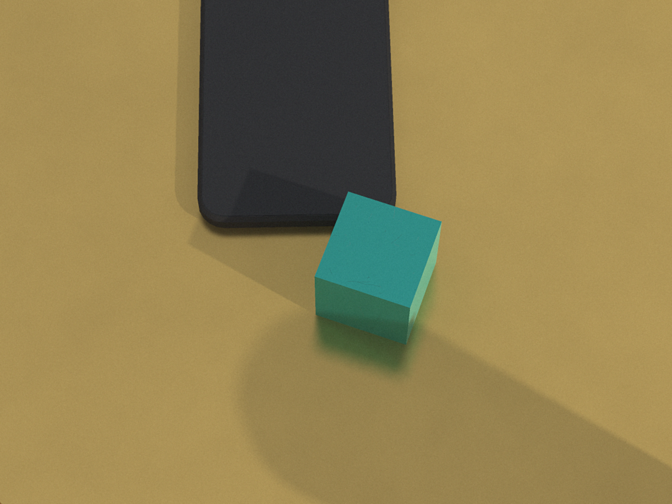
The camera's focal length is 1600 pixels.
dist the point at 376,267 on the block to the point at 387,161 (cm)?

6.4 cm

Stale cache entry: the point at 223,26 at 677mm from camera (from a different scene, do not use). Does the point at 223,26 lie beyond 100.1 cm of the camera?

No

